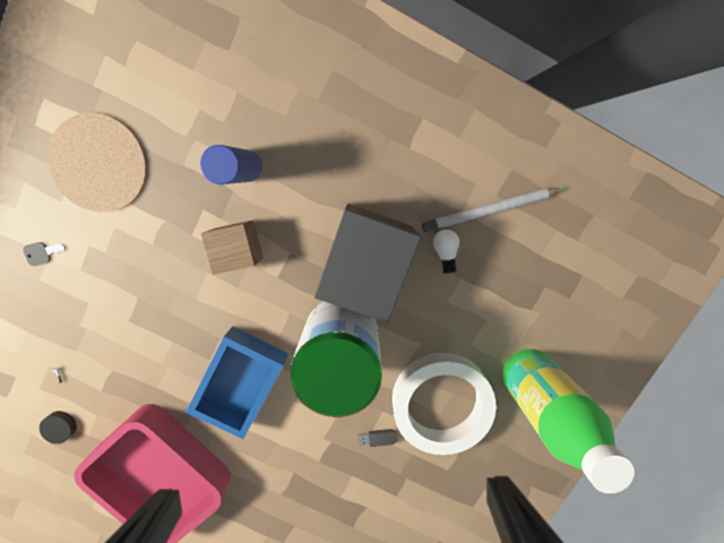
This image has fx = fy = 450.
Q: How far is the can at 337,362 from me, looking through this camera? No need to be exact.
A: 36 centimeters.
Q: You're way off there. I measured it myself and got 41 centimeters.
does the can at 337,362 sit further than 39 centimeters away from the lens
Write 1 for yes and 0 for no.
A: 1
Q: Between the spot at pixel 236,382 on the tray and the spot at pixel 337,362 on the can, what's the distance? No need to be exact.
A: 20 centimeters.
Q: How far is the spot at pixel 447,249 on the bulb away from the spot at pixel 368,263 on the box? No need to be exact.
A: 10 centimeters.
